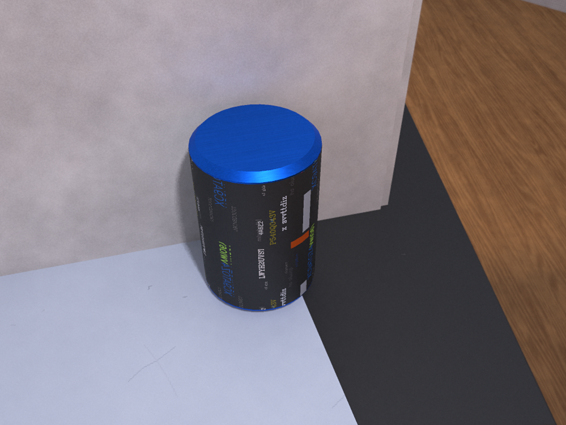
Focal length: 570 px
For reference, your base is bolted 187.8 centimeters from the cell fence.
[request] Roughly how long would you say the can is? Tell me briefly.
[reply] Somewhere around 12.6 centimeters.
